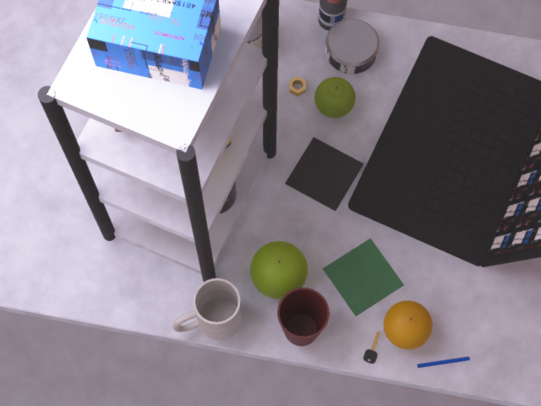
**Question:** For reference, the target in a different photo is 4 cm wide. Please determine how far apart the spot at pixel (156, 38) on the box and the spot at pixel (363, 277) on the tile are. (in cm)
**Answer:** 61.5 cm

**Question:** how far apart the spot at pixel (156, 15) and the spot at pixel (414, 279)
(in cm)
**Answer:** 65.9 cm

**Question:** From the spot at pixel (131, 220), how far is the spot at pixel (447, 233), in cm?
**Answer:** 47.5 cm

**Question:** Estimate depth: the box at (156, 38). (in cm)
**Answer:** 110 cm

